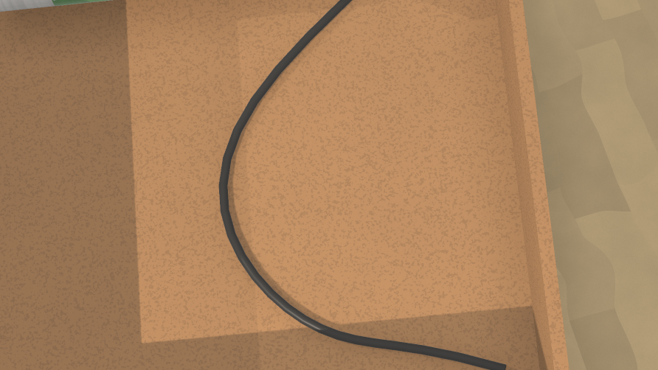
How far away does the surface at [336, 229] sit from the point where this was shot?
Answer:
1.51 m.
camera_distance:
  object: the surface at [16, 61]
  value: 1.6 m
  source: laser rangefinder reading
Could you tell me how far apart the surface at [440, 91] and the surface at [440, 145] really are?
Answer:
0.04 m.
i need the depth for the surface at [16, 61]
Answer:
1.6 m.
